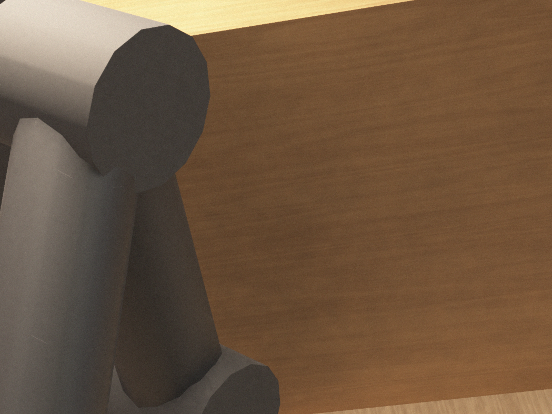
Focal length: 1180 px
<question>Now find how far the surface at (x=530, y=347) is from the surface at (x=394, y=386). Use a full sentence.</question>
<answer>The Euclidean distance from the surface at (x=394, y=386) to the surface at (x=530, y=347) measures 12.9 cm.</answer>
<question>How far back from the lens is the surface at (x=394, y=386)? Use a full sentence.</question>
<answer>The distance from the camera to the surface at (x=394, y=386) is 108.2 cm.</answer>
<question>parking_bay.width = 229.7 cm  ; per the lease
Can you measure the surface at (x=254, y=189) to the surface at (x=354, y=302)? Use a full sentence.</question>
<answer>The surface at (x=254, y=189) and the surface at (x=354, y=302) are 15.2 cm apart.</answer>
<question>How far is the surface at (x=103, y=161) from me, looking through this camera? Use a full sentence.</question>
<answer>Relative to the camera, the surface at (x=103, y=161) sits at a depth of 69.2 cm.</answer>
